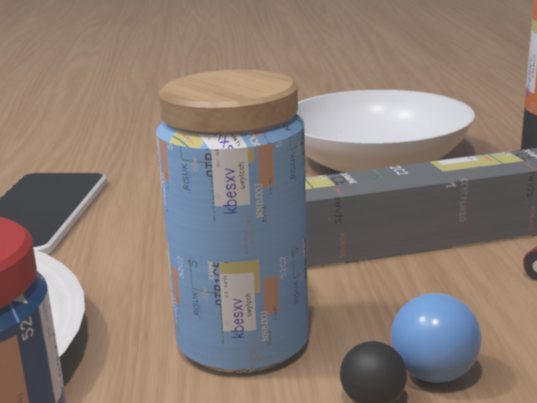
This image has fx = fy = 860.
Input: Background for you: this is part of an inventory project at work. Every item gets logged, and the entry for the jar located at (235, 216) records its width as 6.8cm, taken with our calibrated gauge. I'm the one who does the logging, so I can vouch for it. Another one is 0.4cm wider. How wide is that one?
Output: Going by the figure you gave, it's 7.2cm.
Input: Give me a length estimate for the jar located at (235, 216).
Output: 14.9cm.
